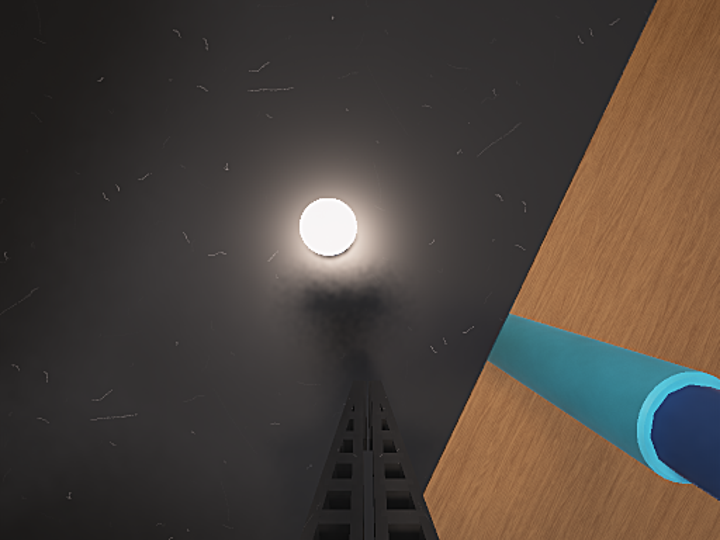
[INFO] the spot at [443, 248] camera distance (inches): 10.5
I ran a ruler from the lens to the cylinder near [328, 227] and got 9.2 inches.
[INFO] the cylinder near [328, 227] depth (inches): 9.2
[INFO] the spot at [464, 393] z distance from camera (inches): 10.7
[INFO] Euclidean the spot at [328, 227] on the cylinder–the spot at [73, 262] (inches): 7.6
